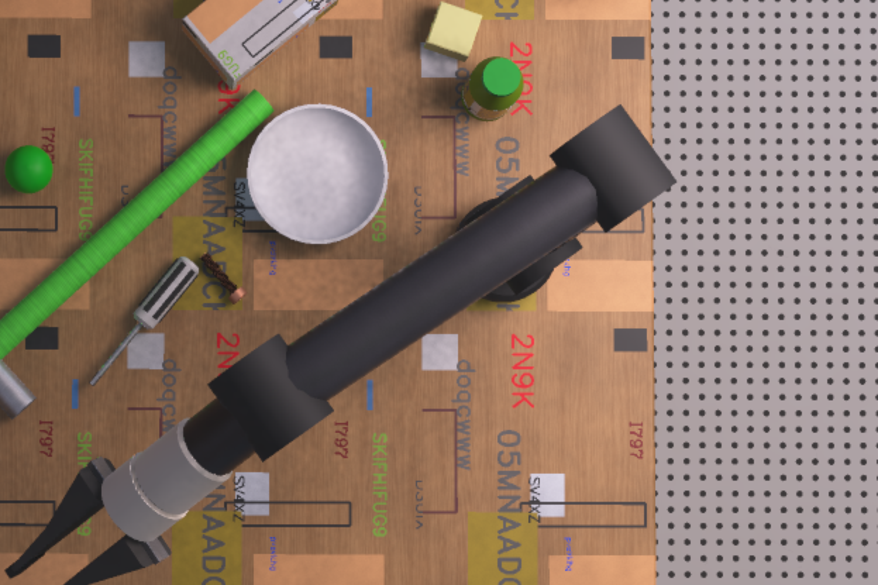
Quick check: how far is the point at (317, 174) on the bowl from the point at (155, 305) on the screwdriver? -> 17 cm
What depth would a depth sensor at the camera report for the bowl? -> 291 cm
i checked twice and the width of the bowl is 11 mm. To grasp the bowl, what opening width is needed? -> I think there's been a mix-up: it looks like 11 cm, not 11 mm.
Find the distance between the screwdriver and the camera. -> 288 cm
